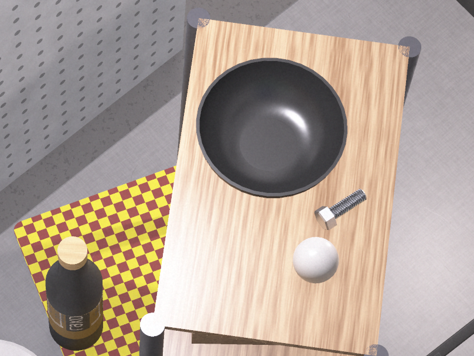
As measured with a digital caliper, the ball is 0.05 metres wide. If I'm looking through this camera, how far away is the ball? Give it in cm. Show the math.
Actual size = 5.0 cm (from the question)
Opposite edges: (294, 253), (337, 267)
Apparent size = sqrt((337 - 294)^2 + (267 - 253)^2) = 45 px
Focal length ≈ 2100 px
Depth = focal length * actual size / apparent size = 2100 * 5.0 / 45 = 233.3 cm
